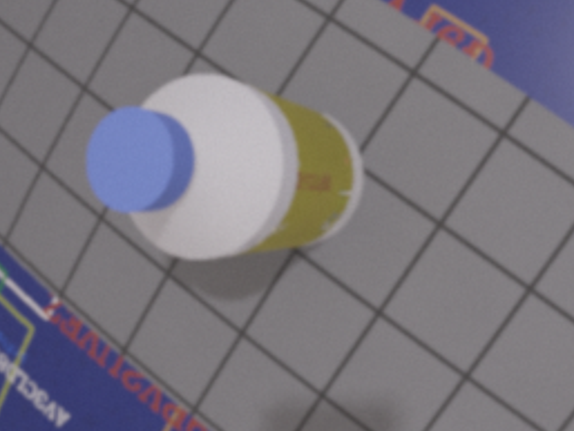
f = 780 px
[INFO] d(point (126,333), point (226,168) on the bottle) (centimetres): 17.8
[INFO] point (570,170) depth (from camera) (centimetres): 31
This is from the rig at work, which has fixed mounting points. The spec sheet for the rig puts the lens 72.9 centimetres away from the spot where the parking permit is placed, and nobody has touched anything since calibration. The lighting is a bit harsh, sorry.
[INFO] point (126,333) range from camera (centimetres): 38.7
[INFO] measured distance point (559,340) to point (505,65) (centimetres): 12.1
